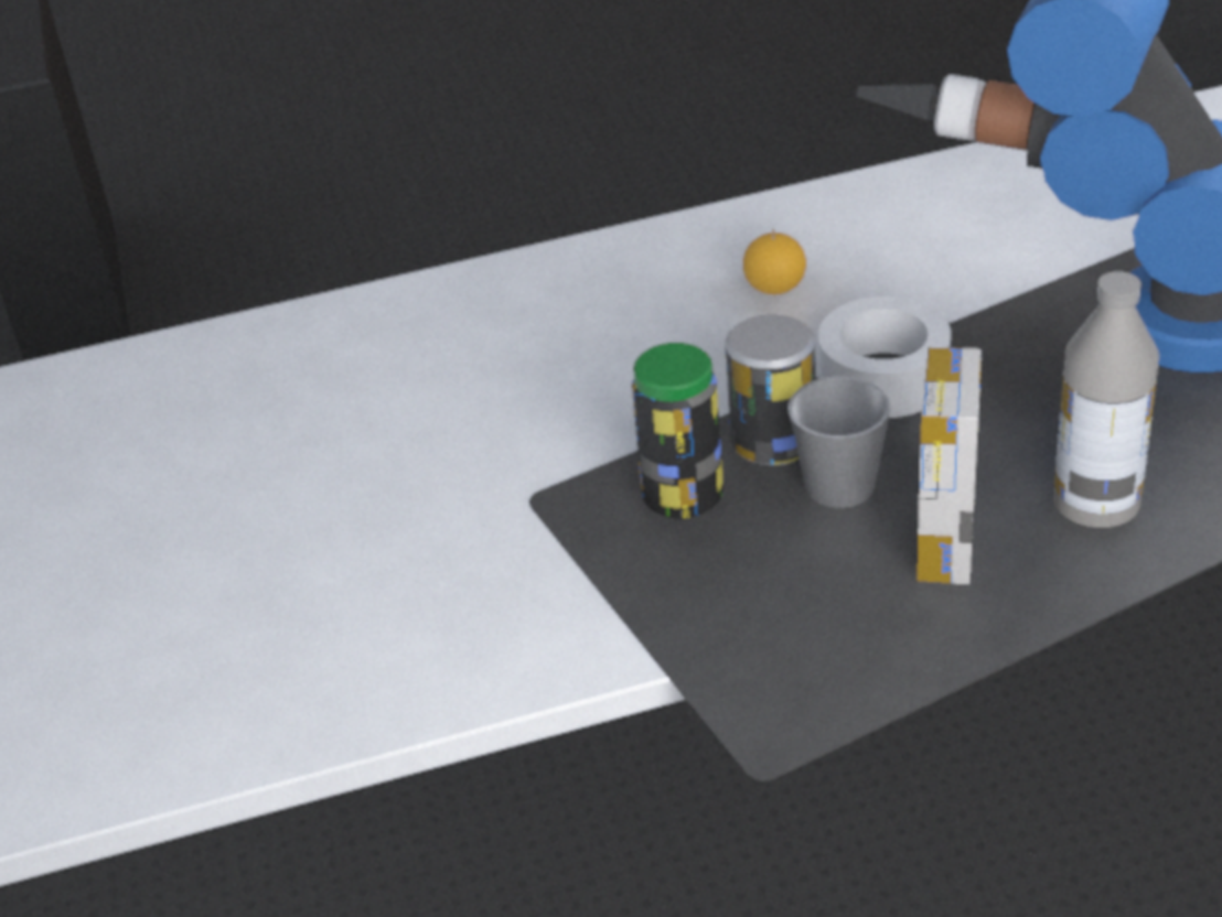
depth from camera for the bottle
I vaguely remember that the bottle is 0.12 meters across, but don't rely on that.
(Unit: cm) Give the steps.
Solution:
Actual size ~ 6.6 cm
Endpoints: (1062, 394), (1151, 404)
Size in the image = sqrt((1151 - 1062)**2 + (404 - 394)**2) = 90 px
Focal length ~ 1880 px
Depth = focal length * actual size / size in the image = 1880 * 6.6 / 90 = 137.9 cm
